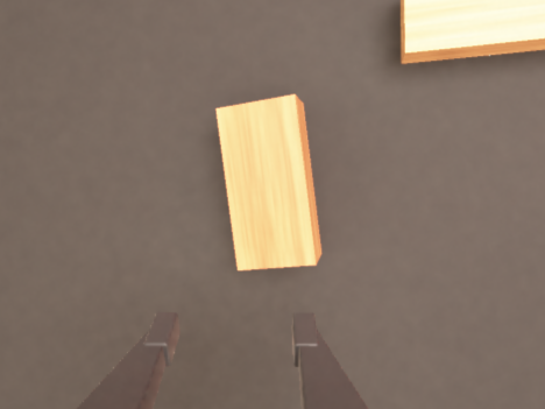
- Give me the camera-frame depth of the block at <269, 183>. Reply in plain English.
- 8.7 inches from the camera.
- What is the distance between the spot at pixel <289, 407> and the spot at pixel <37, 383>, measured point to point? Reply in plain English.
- Roughly 8 inches.
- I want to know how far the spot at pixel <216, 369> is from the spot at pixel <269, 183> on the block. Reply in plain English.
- 5.6 inches
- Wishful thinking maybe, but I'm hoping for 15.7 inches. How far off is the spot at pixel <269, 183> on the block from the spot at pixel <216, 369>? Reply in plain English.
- Somewhere around 5.6 inches.
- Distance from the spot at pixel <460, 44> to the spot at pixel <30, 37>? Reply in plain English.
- Somewhere around 11.4 inches.
